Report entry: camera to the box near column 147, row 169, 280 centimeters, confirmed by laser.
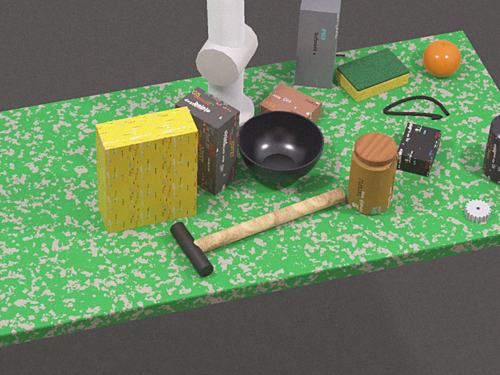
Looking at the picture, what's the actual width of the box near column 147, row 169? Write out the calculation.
Depth: about 280.0 cm (from the question)
Opposite edges: (97, 179), (197, 160)
Span in pixels = sqrt((197 - 97)^2 + (179 - 160)^2) = 102 px
Focal length: about 1670 px
Real span = depth * span in pixels / focal length = 280.0 * 102 / 1670 = 17.1 cm
